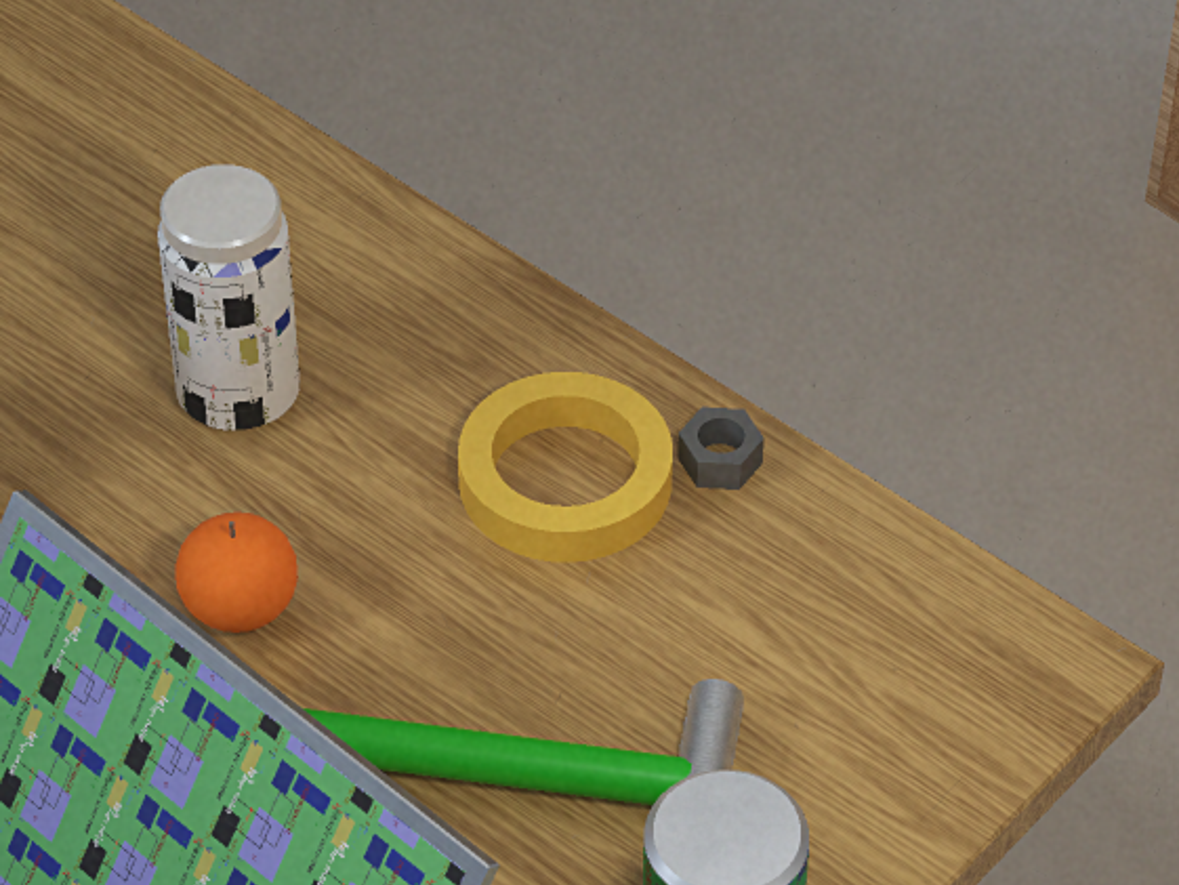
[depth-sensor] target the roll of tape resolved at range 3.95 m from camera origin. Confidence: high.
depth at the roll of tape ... 3.95 m.
